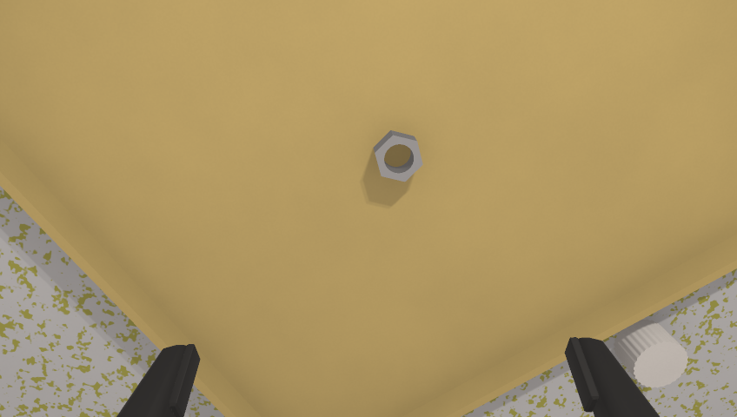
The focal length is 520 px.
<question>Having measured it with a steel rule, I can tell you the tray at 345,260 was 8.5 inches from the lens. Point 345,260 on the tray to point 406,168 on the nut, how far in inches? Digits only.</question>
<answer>1.9</answer>
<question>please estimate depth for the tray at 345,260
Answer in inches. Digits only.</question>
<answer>8.5</answer>
